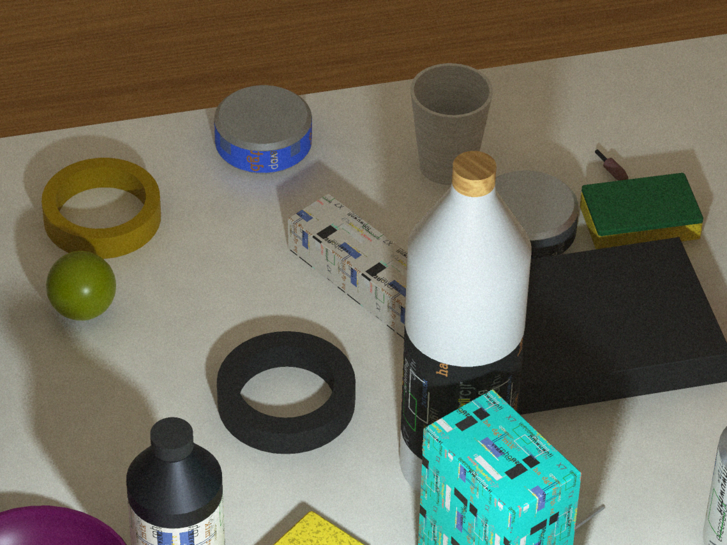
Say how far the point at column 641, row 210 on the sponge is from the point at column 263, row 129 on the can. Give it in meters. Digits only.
0.33

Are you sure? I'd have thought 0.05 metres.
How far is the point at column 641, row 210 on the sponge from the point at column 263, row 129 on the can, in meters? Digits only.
0.33

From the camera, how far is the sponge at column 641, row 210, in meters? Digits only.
2.11

